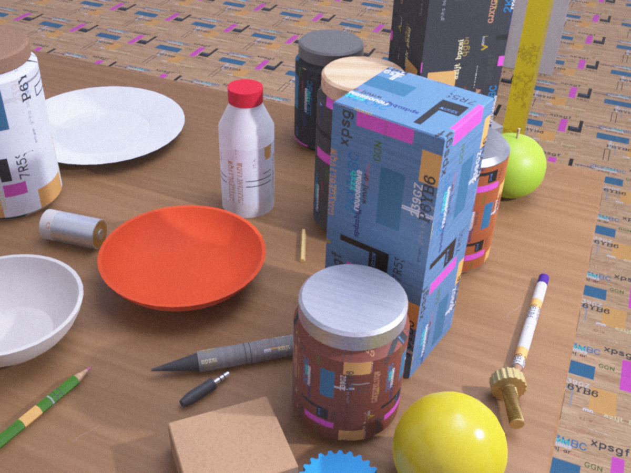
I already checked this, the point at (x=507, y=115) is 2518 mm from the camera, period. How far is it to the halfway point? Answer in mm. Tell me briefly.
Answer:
That comes to 1259 mm.
